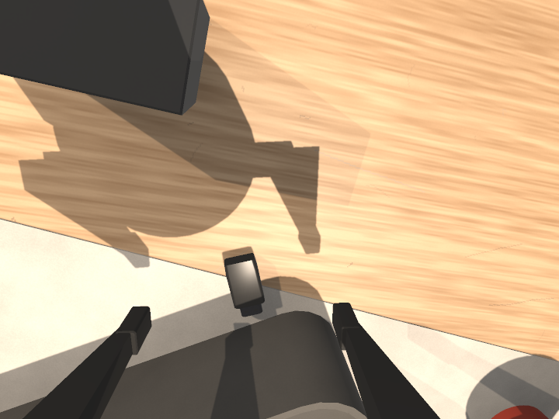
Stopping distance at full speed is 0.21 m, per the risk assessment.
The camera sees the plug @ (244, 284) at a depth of 0.2 m.
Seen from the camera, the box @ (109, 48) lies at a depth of 0.12 m.
